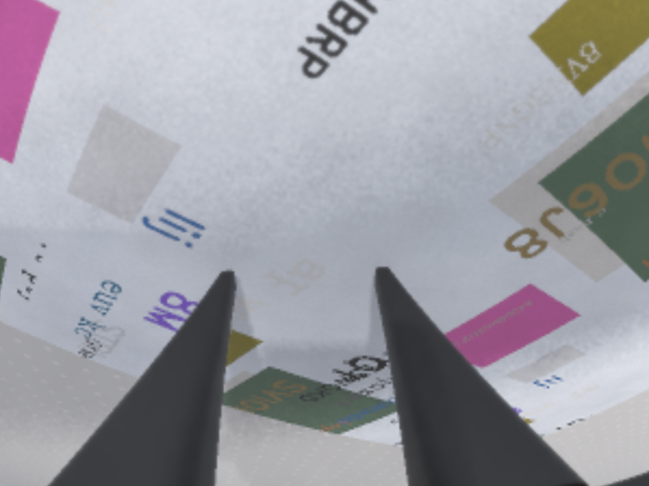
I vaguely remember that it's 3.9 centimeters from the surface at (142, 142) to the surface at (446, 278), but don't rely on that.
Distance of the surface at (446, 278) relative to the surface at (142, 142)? Roughly 7 centimeters.
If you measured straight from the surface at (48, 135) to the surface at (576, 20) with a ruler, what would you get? Straight line: 8.9 centimeters.
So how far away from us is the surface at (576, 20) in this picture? The depth is 5.8 centimeters.
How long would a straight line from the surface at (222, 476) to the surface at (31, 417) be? Close to 11.9 centimeters.
